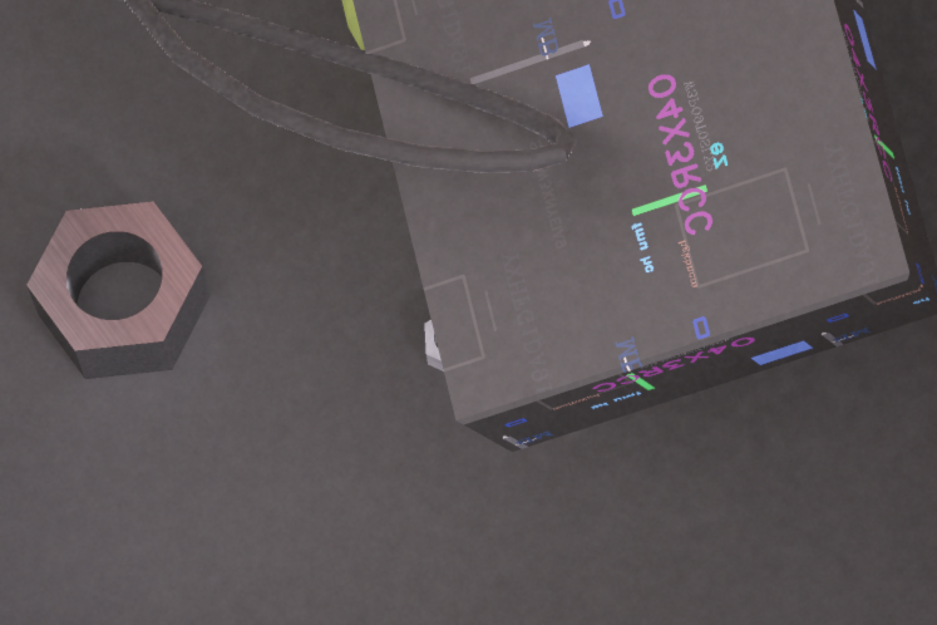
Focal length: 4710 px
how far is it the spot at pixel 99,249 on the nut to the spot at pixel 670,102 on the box 5in
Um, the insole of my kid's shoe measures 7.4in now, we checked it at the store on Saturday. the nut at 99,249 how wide 1.1in
